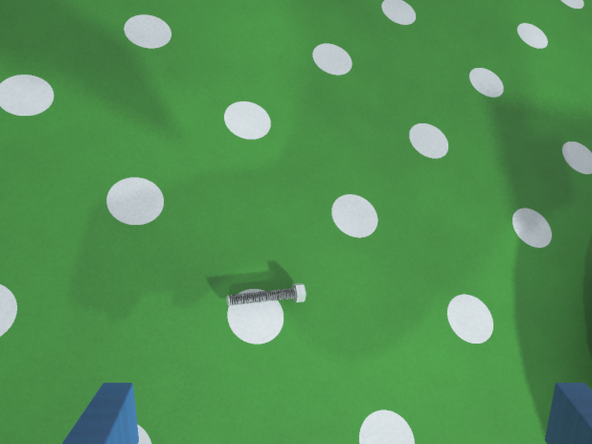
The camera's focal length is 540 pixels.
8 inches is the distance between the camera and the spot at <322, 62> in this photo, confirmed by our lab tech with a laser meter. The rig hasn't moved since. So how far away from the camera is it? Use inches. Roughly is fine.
8

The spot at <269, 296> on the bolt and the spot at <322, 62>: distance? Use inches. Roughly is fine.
4

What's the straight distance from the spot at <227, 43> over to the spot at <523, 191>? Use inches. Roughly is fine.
5

